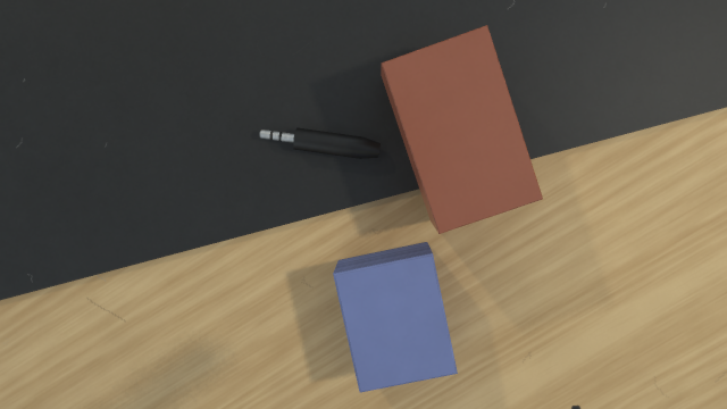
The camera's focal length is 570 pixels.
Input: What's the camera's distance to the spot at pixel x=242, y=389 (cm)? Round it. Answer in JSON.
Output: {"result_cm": 24}
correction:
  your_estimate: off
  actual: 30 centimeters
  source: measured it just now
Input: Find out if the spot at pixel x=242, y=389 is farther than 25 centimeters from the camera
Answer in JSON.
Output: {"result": true}
